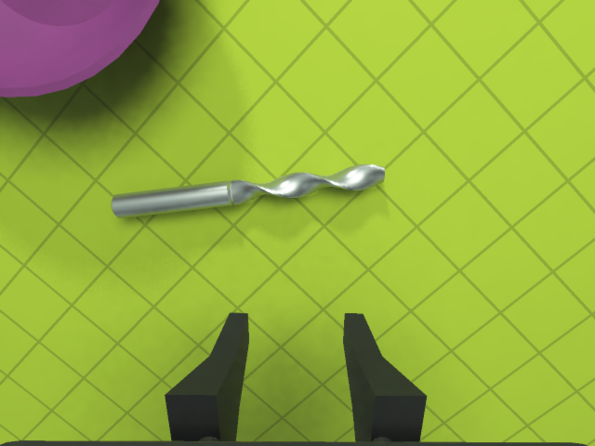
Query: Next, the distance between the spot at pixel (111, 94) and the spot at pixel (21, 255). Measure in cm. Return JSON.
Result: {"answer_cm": 9}
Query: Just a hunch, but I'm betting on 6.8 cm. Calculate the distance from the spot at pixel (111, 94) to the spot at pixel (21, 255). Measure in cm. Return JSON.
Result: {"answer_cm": 9}
